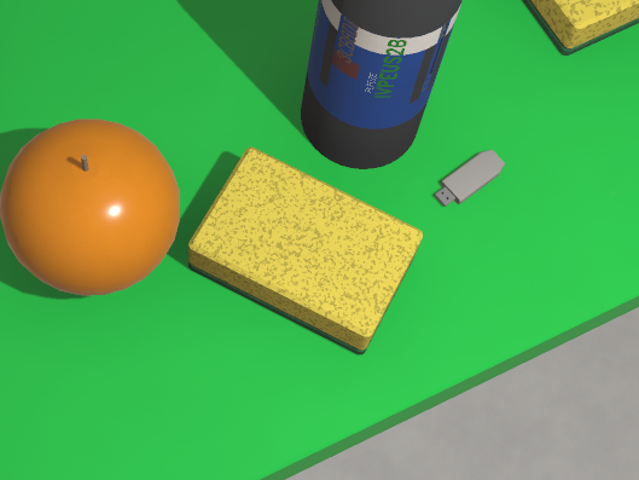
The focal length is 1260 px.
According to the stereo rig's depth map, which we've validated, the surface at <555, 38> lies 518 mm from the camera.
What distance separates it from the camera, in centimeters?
51.8 centimetres.
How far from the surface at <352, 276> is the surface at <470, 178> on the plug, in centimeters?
7.2 centimetres
